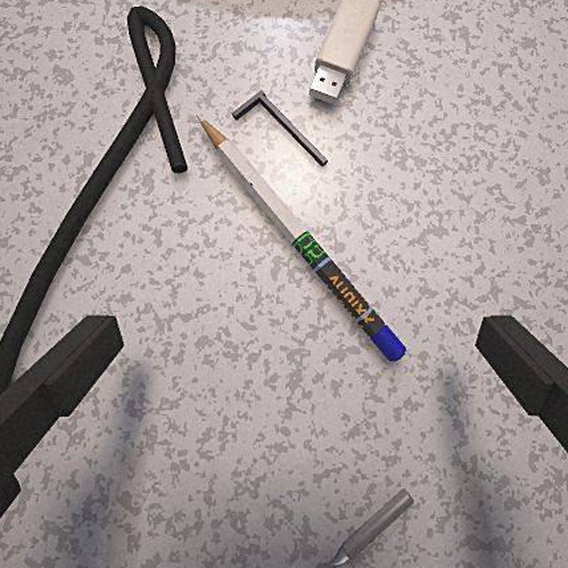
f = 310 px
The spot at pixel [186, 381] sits 11.7cm from the camera.
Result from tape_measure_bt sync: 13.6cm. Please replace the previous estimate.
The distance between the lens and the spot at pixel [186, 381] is 13.6cm.
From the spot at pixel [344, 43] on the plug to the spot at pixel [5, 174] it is 16.8cm.
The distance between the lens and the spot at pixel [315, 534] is 13cm.
